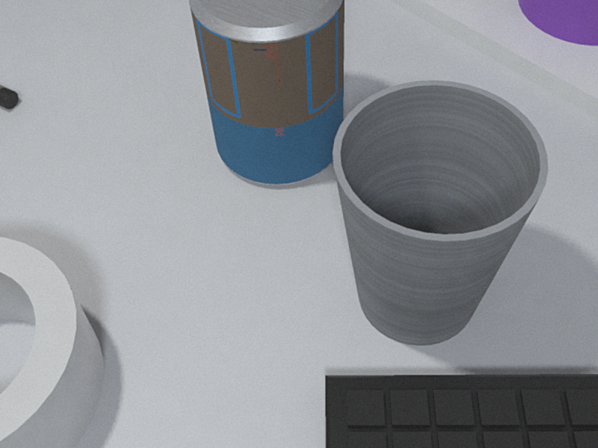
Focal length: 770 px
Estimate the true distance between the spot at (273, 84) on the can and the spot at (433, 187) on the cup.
9.1 centimeters
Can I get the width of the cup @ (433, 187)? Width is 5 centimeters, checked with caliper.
5 centimeters
